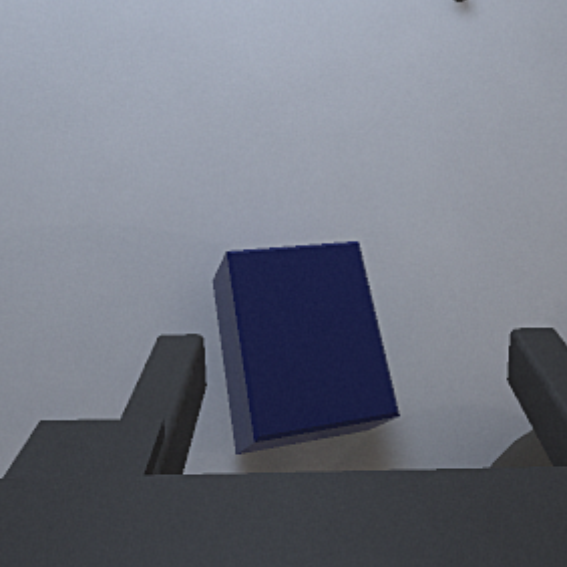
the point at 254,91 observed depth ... 28 centimeters
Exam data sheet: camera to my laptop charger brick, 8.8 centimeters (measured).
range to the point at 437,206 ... 29 centimeters
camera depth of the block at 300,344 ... 22 centimeters
